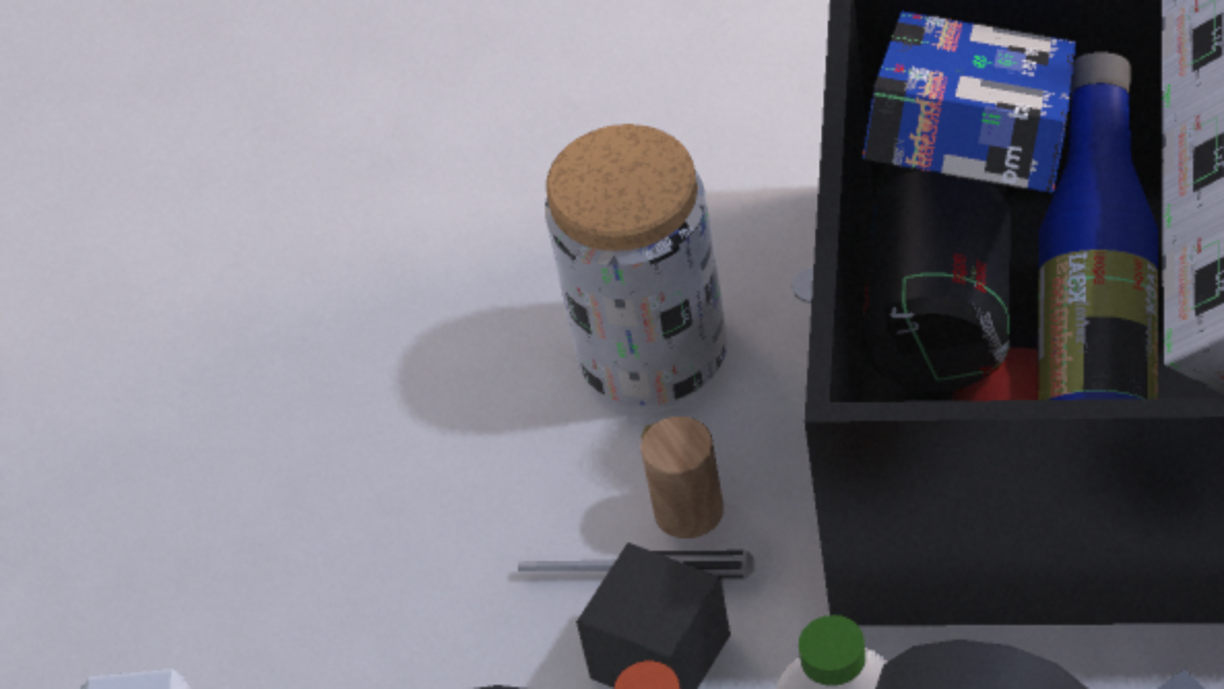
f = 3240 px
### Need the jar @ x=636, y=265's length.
about 0.15 metres

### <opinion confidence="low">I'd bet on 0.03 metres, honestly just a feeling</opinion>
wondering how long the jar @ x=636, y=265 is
about 0.15 metres

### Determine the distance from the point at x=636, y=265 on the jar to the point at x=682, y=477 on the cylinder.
about 0.11 metres

